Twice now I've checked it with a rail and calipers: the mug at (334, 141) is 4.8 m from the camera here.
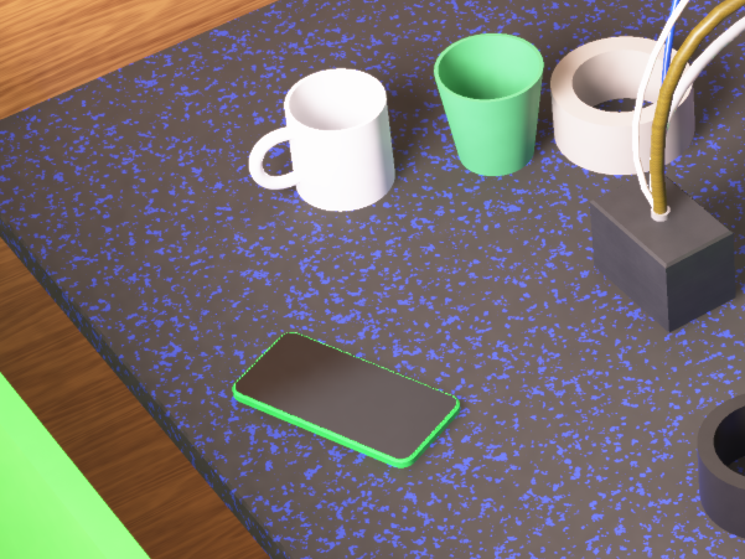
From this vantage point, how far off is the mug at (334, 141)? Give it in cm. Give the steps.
Distance from the camera ≈ 480.0 cm (your figure)
So the depth is 480.0 cm.
